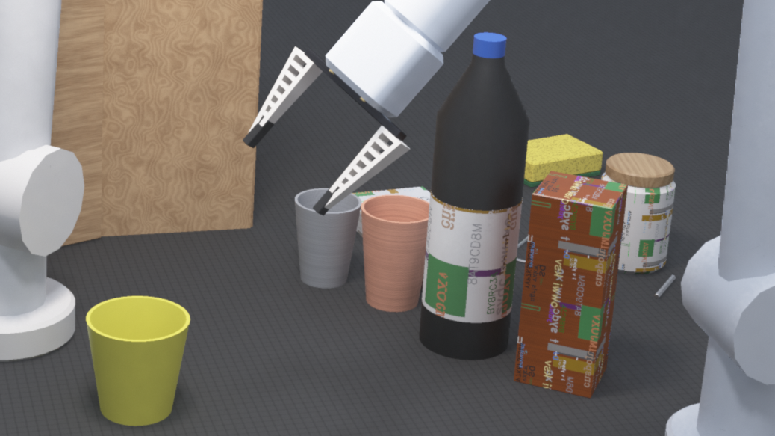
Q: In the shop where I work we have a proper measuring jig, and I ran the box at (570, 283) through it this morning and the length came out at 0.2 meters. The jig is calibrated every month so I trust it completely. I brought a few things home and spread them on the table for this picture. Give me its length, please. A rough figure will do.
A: 0.2 meters
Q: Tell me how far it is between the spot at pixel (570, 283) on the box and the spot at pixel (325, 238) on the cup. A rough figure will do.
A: 0.3 meters
